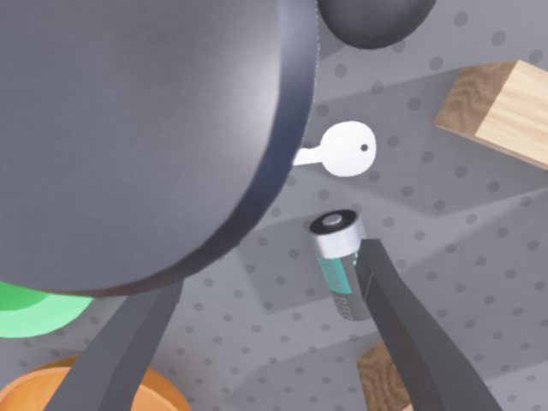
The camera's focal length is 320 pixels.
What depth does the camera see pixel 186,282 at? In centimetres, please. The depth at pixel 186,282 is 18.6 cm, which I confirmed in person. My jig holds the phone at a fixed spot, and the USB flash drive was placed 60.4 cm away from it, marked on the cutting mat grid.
18.6

